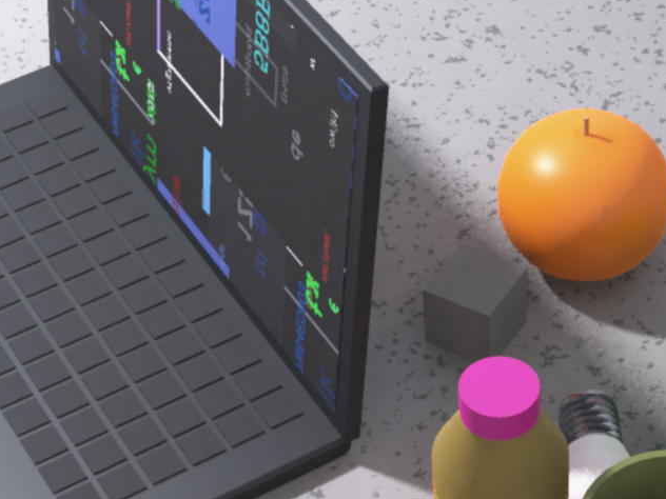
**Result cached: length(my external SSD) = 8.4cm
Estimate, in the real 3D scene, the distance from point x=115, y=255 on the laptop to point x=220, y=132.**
Approximately 10.4cm.

